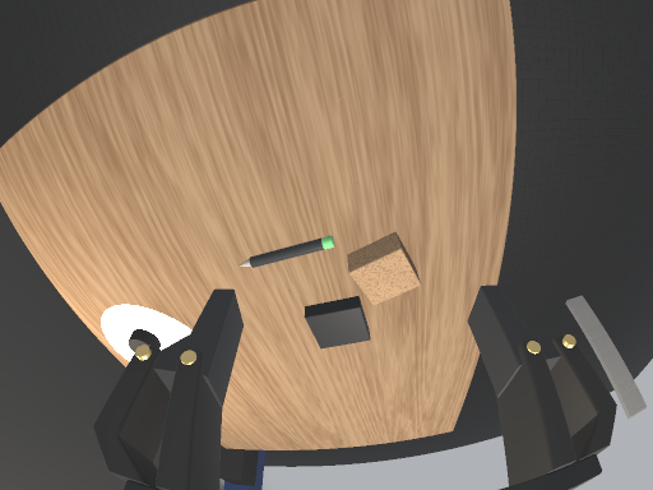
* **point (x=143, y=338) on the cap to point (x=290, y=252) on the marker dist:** 12.9 inches
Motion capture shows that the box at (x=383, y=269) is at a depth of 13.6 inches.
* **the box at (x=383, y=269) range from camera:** 13.6 inches
